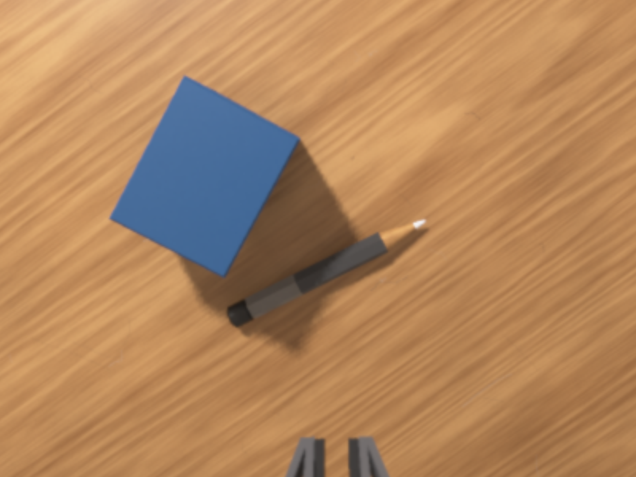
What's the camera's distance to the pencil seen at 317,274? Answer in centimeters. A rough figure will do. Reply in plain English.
The pencil seen at 317,274 has a depth from the camera of 23 centimeters.
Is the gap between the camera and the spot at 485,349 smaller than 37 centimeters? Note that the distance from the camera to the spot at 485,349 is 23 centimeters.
Yes
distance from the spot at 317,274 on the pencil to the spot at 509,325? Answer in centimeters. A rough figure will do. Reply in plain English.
Taking depth into account, the spot at 317,274 on the pencil and the spot at 509,325 are 8 centimeters apart.
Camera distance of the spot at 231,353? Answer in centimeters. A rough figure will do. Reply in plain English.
Measured from the camera, the spot at 231,353 is 23 centimeters away.
